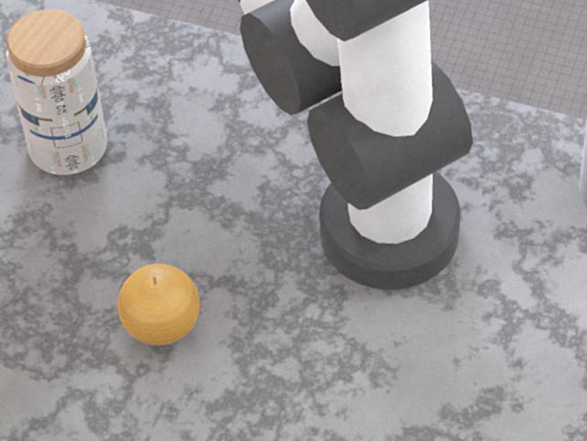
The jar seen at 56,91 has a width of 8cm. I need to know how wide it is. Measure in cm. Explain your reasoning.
Actual size = 8.0 cm (given)
No estimate is needed, so the answer is 8.0 cm.
